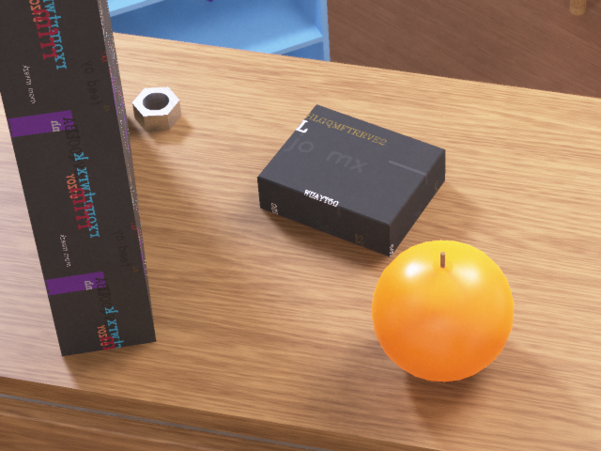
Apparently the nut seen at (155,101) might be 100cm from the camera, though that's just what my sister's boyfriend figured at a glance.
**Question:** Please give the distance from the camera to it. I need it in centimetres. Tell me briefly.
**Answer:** Estimated at 115.7 centimeters.

